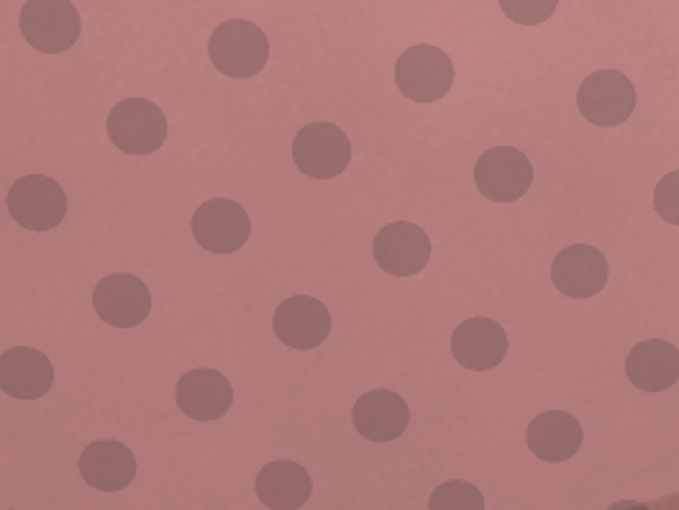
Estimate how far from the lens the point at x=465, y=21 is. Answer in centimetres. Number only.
16.9
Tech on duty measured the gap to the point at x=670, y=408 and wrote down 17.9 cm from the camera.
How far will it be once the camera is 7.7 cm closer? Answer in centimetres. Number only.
10.2
